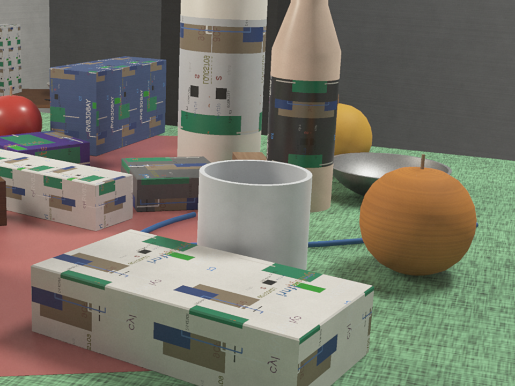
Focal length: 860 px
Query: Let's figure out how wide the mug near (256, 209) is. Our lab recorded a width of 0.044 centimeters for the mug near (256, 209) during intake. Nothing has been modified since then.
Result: That 0.044 centimeters doesn't fit this picture. I'd estimate 6.9 centimeters.
